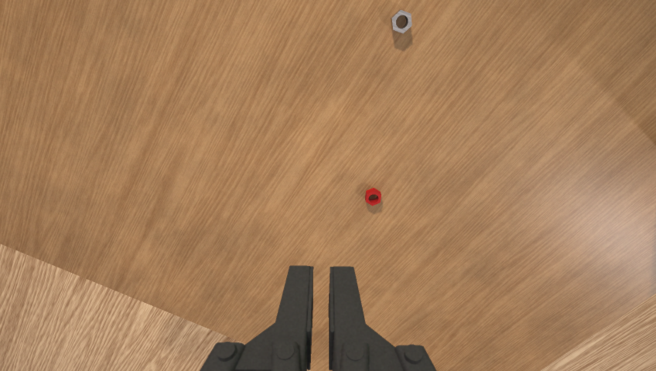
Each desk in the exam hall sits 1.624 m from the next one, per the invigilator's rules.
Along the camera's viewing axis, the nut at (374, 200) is 0.3 m out.
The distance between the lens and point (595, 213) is 0.311 m.
